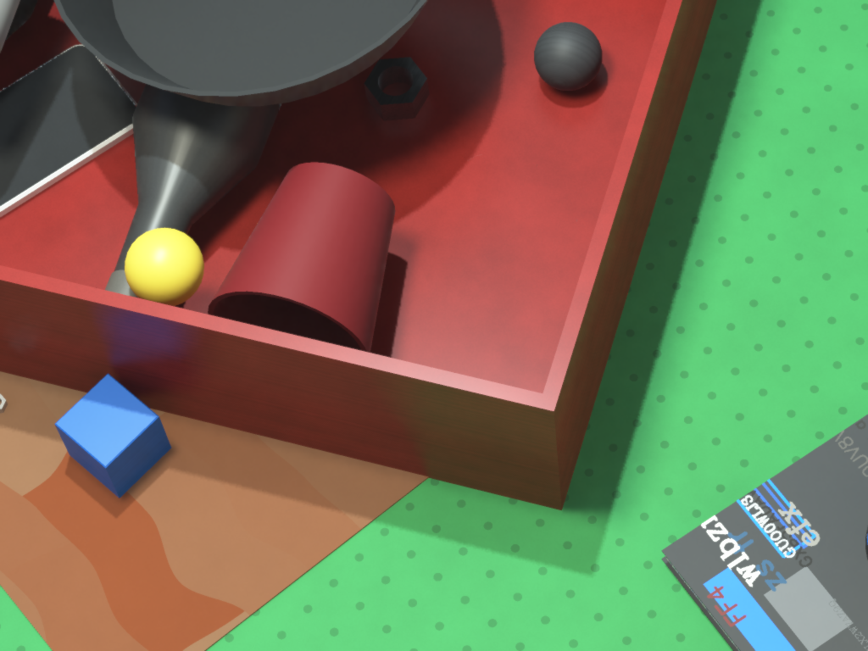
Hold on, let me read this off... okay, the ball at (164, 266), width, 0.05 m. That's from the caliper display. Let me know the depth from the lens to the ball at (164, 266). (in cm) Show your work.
Real span ≈ 5.0 cm (as stated)
Edge pixels: (126, 256), (203, 274)
Apparent span = √((203 − 126)² + (274 − 256)²) = 79 px
Focal length ≈ 2470 px
Distance = focal length × real span ÷ apparent span = 2470 × 5.0 ÷ 79 = 156.3 cm
